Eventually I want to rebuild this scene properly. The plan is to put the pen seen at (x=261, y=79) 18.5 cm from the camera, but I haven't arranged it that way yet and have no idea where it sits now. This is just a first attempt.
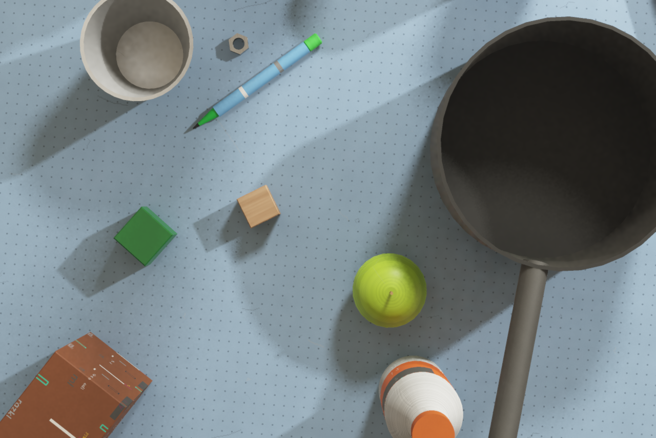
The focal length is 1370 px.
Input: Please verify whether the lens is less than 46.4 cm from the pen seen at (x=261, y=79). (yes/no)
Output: No
